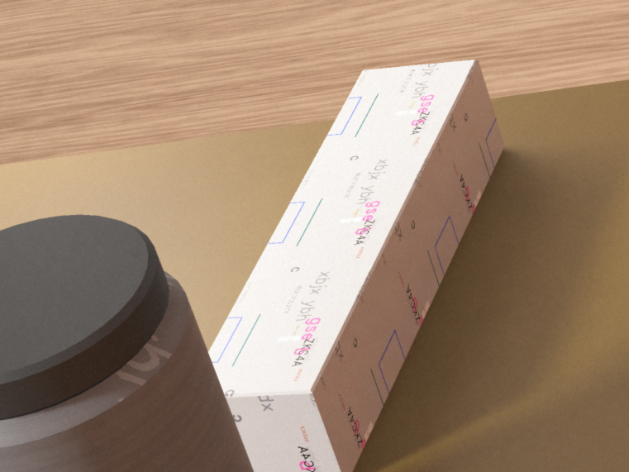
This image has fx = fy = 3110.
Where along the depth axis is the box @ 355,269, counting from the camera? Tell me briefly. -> I'd estimate 104.4cm.
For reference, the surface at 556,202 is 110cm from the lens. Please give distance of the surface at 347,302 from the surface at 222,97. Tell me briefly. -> 163.8cm
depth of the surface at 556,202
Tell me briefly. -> It's 110cm.
